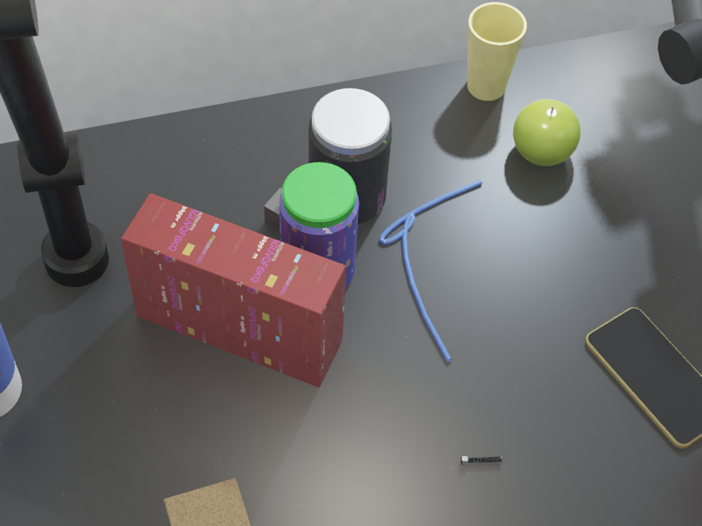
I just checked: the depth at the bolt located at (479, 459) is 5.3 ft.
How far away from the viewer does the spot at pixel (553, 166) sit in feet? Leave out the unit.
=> 6.2
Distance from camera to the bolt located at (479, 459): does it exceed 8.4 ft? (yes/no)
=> No
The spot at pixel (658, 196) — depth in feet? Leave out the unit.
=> 6.1
